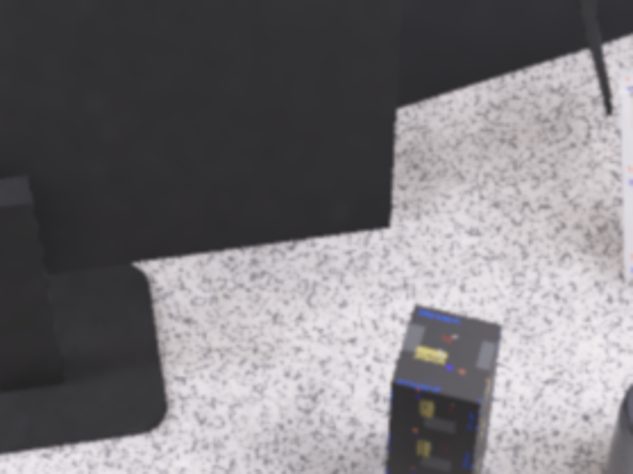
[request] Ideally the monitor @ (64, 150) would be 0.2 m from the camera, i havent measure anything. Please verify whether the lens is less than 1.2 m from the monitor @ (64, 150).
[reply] No.
